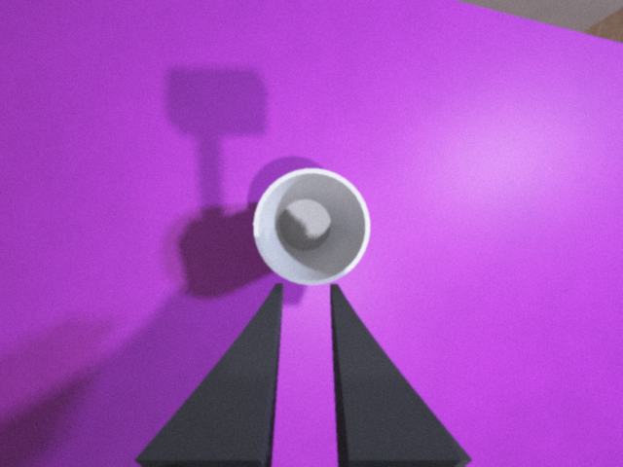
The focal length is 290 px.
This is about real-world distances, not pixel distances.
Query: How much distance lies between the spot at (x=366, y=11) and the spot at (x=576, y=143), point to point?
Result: Somewhere around 25 cm.
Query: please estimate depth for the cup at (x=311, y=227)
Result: It's about 28 cm away.
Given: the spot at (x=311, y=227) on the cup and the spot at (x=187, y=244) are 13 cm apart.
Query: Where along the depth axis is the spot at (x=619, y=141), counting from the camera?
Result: Depth: 33 cm.
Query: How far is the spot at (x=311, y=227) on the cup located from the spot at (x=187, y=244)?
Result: No need to estimate: it's 13 cm.
